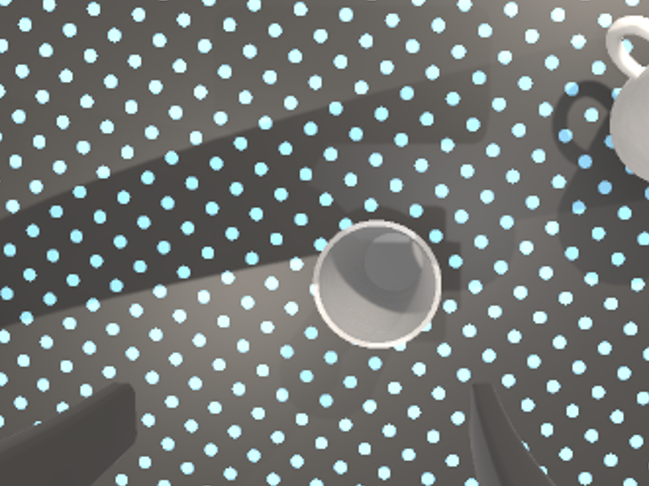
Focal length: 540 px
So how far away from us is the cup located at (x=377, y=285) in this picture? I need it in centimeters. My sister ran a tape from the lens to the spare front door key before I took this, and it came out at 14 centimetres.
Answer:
Roughly 39.9 centimetres from the viewpoint.
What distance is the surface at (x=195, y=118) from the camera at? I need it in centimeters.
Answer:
It's 42.2 centimetres away.
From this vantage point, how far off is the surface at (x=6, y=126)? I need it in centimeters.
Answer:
Roughly 45.4 centimetres from the viewpoint.
